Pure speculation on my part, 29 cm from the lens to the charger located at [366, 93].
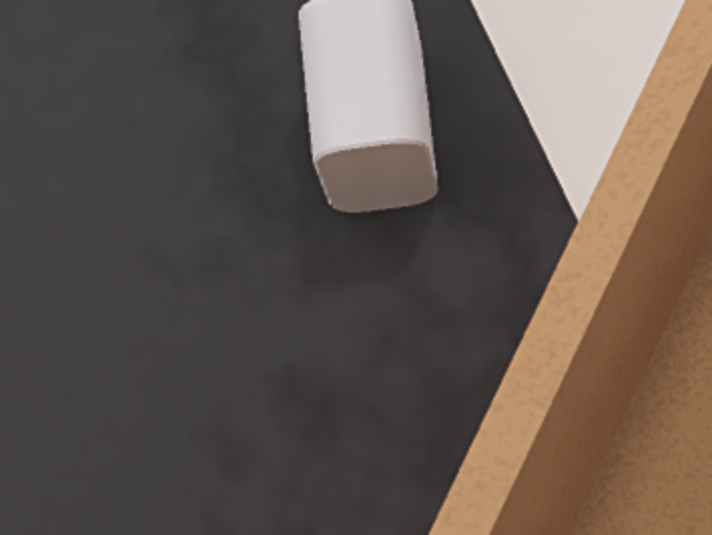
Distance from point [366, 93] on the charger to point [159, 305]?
6.8 cm
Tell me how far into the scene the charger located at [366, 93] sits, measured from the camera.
40.2 cm
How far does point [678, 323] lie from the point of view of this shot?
41.8 cm
